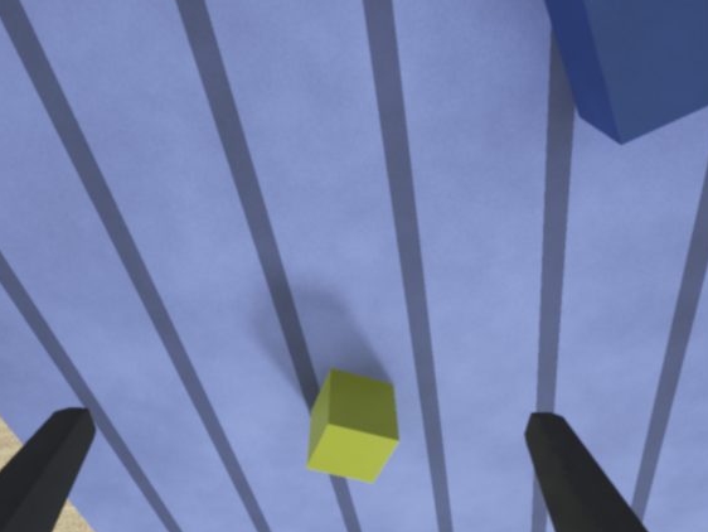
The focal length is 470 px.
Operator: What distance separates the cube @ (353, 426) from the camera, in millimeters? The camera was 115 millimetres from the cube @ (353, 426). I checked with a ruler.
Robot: The depth is 115 millimetres.
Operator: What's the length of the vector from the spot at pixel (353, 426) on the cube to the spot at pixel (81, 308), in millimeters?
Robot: I get 74 millimetres.
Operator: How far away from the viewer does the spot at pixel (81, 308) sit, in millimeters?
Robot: 117 millimetres.
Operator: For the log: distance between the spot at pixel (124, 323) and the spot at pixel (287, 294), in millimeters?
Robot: 43 millimetres
